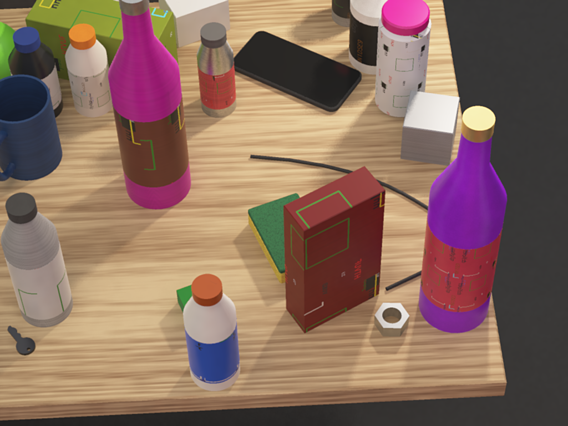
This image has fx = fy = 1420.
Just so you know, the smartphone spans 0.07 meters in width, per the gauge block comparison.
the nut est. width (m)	0.04
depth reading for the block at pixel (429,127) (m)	1.63
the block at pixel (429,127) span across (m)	0.06
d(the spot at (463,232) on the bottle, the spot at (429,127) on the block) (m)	0.27
